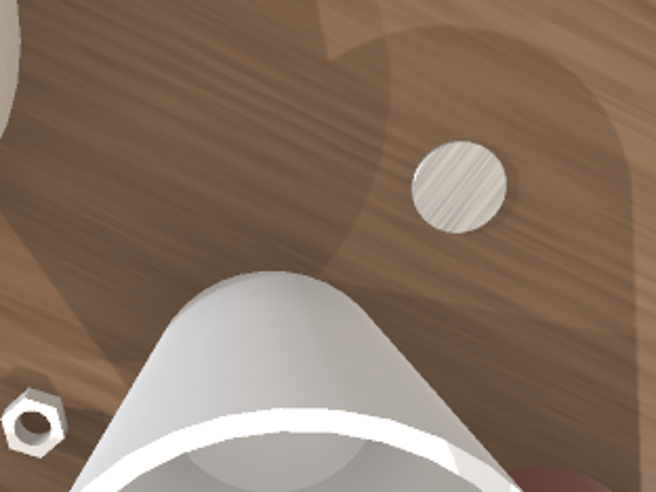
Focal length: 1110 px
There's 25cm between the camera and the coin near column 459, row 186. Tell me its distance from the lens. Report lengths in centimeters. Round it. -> 25
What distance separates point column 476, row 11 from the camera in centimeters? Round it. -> 24
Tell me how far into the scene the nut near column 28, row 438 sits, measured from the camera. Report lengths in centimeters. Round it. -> 25
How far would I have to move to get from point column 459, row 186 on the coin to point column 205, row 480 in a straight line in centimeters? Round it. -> 9
